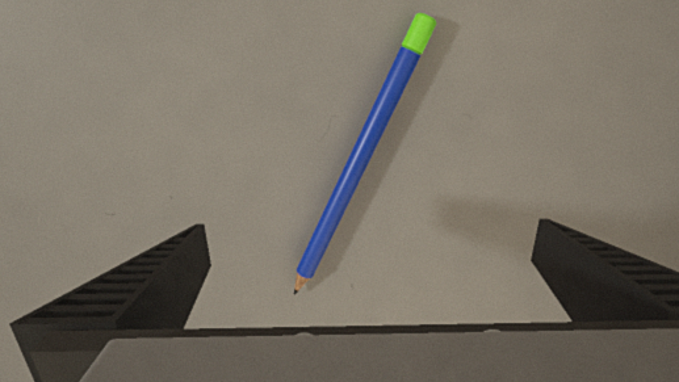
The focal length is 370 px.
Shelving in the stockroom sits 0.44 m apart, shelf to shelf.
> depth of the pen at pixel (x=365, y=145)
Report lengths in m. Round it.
0.17 m
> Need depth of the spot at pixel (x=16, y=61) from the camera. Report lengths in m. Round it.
0.15 m
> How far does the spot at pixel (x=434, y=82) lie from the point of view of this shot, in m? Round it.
0.17 m
